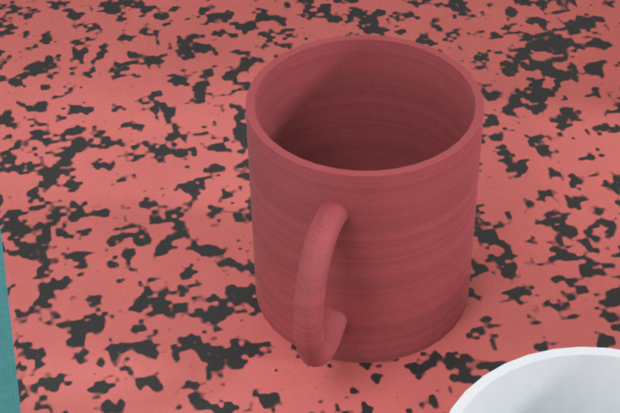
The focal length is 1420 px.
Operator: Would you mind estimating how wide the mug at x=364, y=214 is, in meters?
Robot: 0.082m
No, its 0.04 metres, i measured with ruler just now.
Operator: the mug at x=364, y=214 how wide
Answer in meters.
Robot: 0.04m
